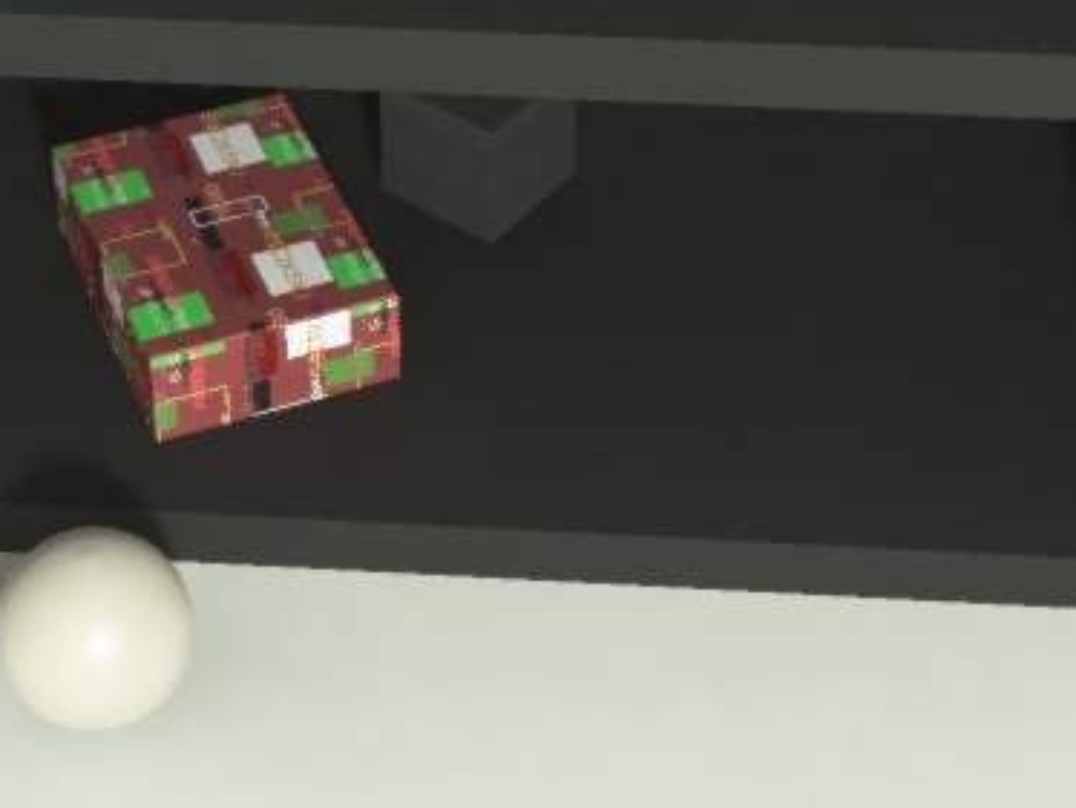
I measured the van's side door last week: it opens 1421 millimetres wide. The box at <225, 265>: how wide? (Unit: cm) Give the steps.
Depth ≈ 82.6 cm
Opposite edges: (92, 298), (359, 227)
Size in the image = √((359 − 92)² + (298 − 227)²) = 276 px
Focal length ≈ 3120 px
Physical size = depth × size in the image / focal length = 82.6 × 276 / 3120 = 7.3 cm
